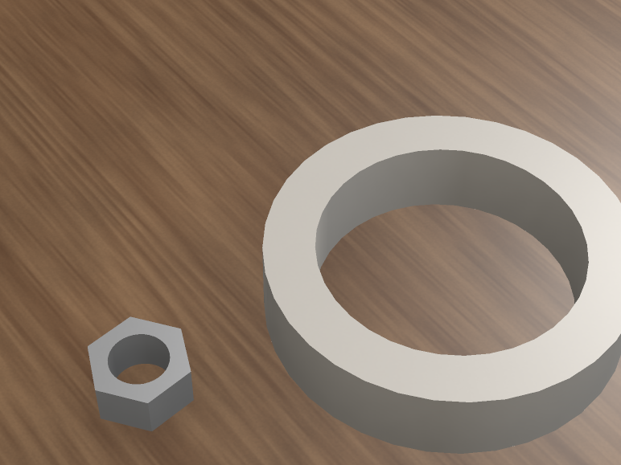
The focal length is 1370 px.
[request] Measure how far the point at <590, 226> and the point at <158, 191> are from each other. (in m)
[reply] 0.134 m.
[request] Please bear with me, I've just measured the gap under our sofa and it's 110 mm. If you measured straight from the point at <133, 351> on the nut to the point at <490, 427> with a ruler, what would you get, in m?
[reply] 0.1 m.
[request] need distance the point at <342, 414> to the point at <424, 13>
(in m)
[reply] 0.176 m.
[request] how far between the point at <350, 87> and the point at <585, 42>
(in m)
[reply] 0.086 m.
